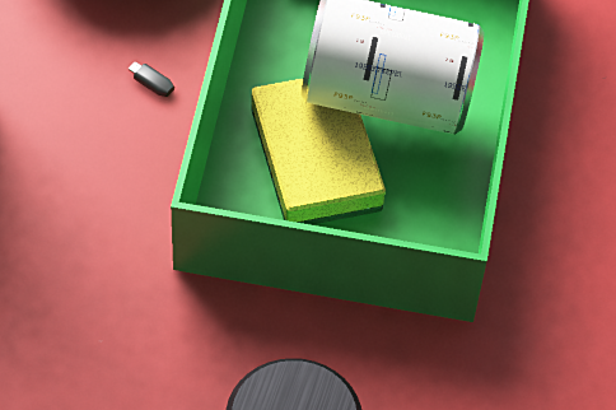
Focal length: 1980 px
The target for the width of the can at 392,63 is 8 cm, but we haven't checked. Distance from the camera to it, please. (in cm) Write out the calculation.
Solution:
Real span ≈ 7.2 cm
Edge pixels: (380, 117), (404, 9)
Span in pixels = √((404 - 380)² + (117 - 9)²) = 111 px
Distance = focal length · real span / span in pixels = 1980 · 7.2 / 111 = 128.4 cm
